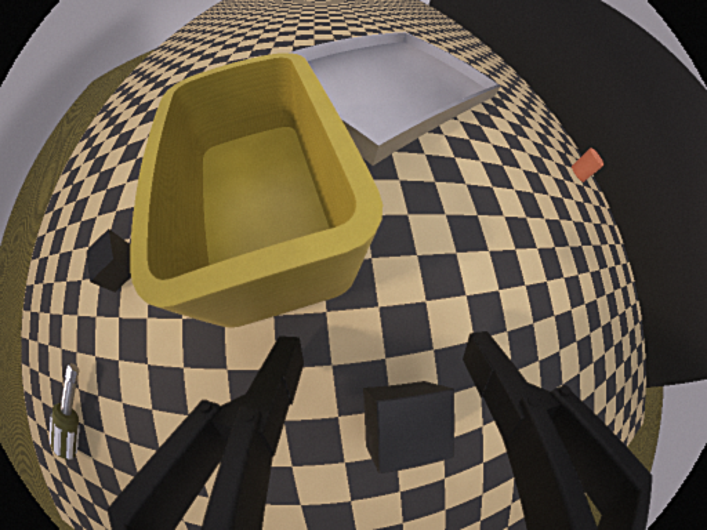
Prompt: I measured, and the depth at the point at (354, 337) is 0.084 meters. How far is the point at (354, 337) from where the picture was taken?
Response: It's 0.084 meters, as stated.

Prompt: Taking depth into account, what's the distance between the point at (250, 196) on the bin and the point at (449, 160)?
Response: I get 0.103 meters.

